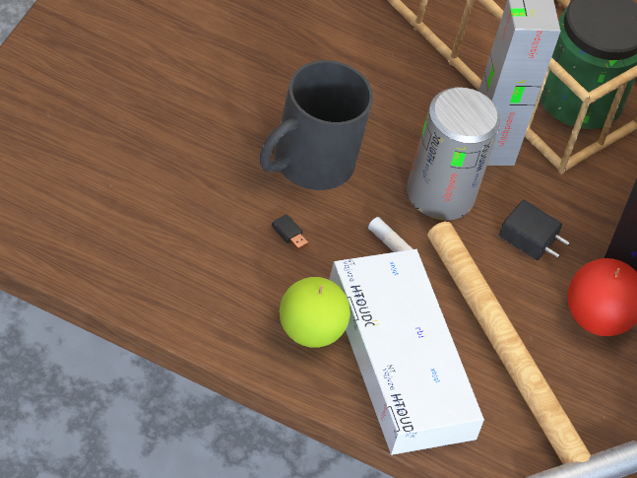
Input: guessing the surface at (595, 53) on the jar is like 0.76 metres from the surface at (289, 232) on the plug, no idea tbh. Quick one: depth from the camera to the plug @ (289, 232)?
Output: I'd say 2.24 metres.
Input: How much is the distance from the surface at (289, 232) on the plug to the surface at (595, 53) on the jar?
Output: Around 0.34 metres.
